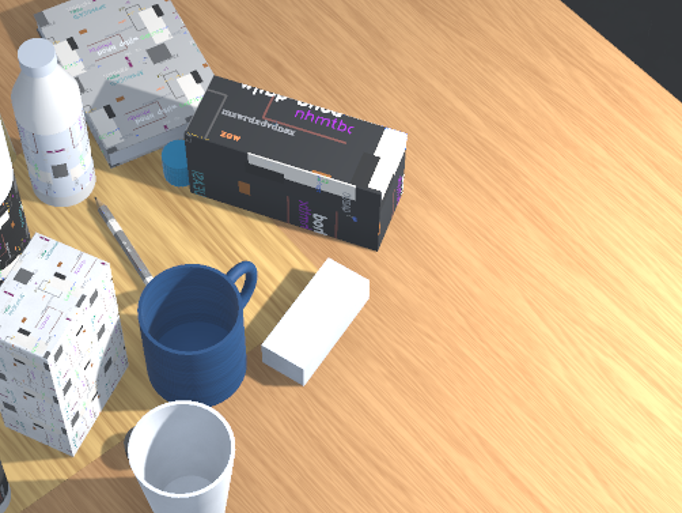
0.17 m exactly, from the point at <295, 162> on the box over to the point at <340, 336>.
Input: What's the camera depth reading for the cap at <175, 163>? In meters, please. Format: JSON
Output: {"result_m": 1.79}
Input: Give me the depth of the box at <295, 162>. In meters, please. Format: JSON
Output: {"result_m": 1.71}
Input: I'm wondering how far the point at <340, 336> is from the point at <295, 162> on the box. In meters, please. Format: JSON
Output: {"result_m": 0.17}
